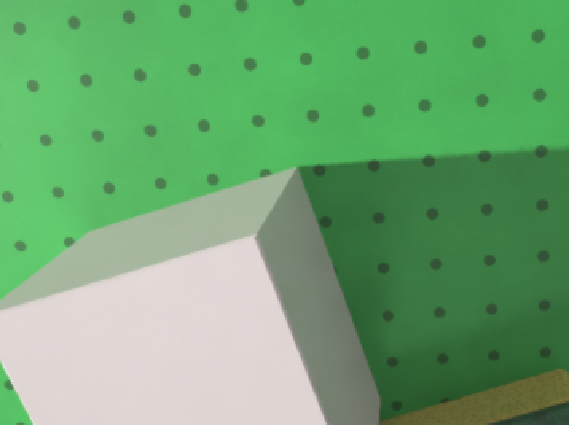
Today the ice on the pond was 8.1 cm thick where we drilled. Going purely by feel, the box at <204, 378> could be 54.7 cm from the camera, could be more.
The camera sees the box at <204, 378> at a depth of 22 cm.
